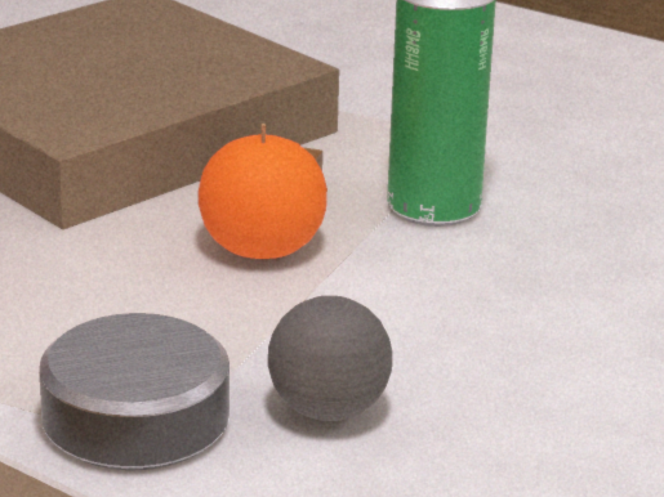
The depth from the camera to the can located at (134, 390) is 77.6 centimetres.
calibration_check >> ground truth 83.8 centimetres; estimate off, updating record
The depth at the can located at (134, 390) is 83.8 centimetres.
